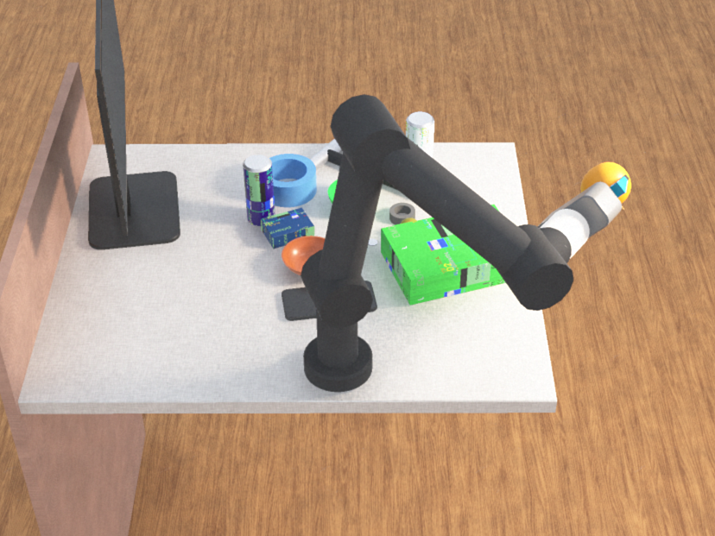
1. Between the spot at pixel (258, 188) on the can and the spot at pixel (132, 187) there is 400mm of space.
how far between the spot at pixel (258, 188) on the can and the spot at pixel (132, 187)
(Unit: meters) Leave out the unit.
0.4
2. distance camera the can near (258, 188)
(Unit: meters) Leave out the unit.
3.04
